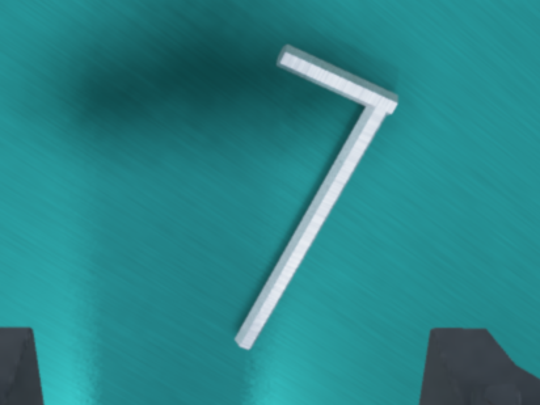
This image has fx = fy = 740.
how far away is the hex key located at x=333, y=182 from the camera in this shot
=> It's roughly 0.195 meters from the lens.
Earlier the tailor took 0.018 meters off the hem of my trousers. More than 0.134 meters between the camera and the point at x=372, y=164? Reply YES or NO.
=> YES
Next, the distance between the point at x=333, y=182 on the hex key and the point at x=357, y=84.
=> ~0.027 meters
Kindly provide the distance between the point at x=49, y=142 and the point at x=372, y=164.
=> Around 0.085 meters, point to point.
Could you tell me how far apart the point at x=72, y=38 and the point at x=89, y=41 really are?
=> Approximately 0.004 meters.
